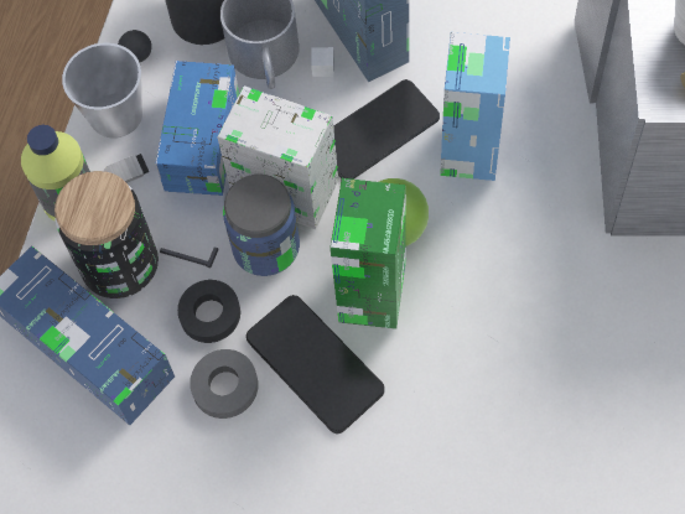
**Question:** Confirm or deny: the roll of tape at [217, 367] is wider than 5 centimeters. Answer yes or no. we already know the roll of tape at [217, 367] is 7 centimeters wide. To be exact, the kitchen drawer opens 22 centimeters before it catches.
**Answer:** Yes.

